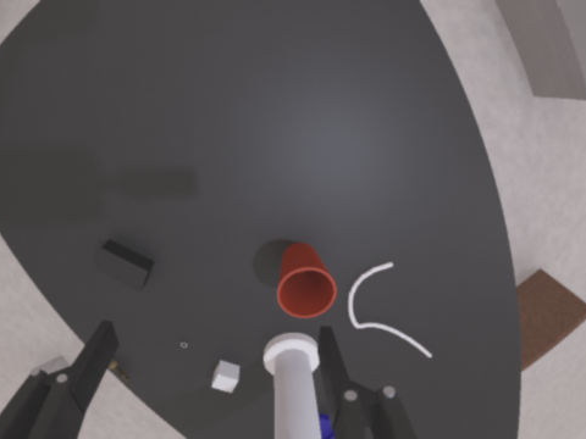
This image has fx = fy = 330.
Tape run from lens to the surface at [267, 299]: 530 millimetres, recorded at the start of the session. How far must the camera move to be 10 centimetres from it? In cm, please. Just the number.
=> 43
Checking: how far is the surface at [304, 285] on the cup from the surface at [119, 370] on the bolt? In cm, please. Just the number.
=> 43.4
